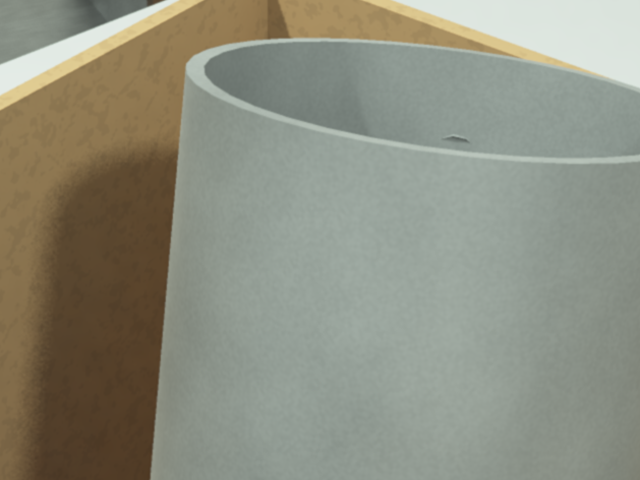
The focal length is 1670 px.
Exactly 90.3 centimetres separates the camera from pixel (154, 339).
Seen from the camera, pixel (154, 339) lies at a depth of 90.3 centimetres.
